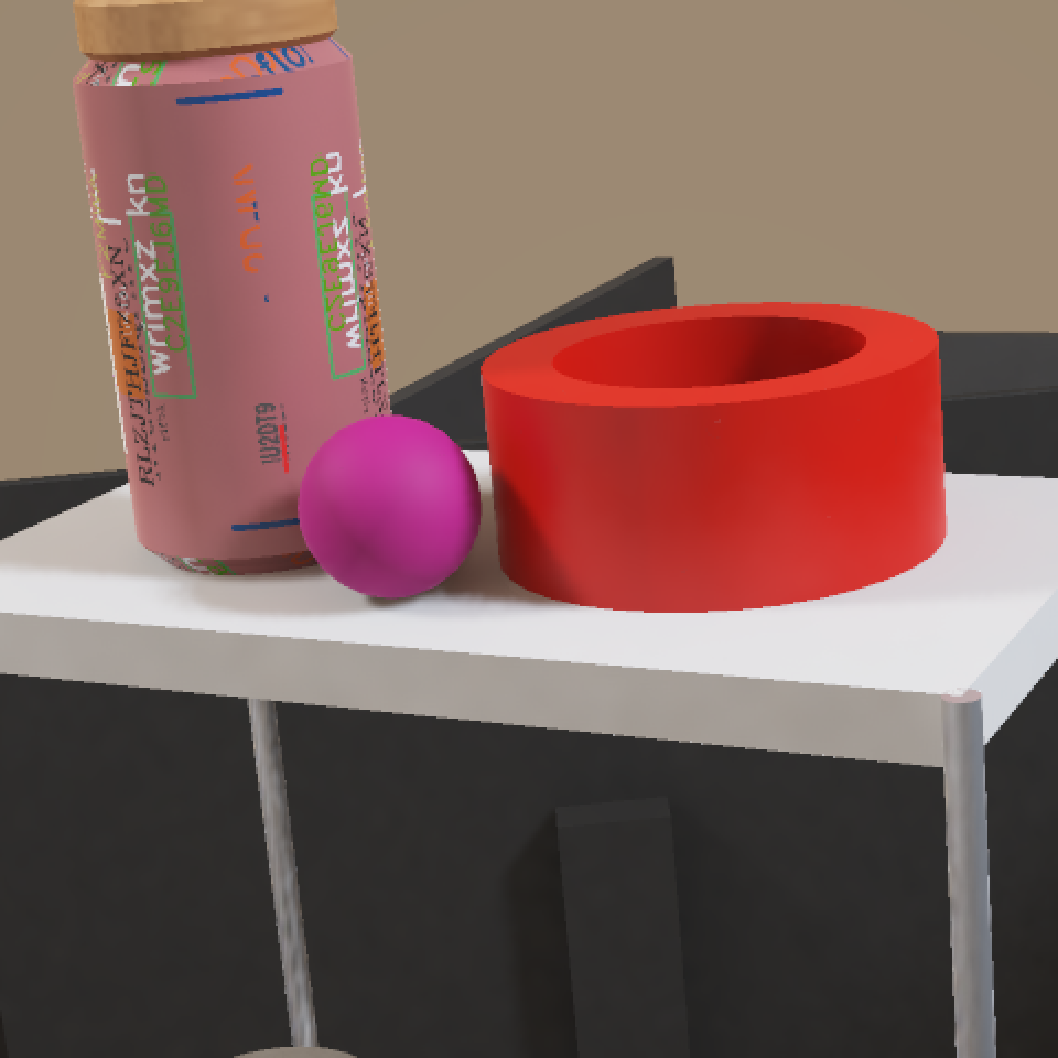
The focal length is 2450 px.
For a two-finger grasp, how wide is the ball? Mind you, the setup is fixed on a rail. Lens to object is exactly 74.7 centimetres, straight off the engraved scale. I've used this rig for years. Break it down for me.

Distance = 74.7 cm (as stated)
Edge pixels: (325, 570), (453, 442)
Size in the image = sqrt((453 - 325)**2 + (570 - 442)**2) = 181 px
Actual size = distance * size in the image / focal length = 74.7 * 181 / 2450 = 5.5 cm
